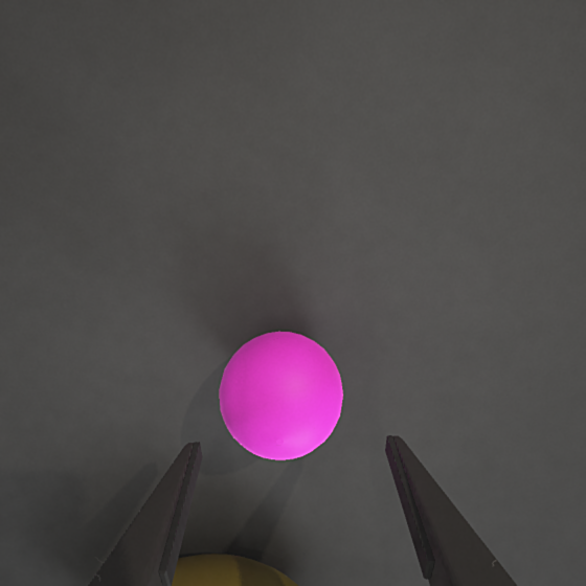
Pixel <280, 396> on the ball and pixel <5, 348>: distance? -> About 10.9 cm
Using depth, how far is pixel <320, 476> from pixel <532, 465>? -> About 9.5 cm
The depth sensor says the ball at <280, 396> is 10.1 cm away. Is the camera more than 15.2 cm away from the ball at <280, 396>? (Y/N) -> N
